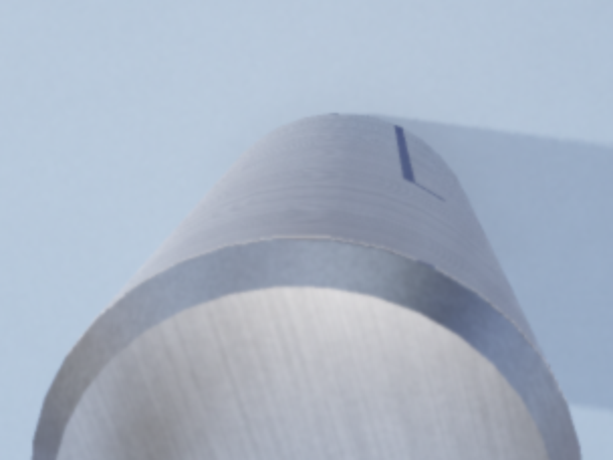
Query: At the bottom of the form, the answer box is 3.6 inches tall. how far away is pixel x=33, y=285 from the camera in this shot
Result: Approximately 8.8 inches
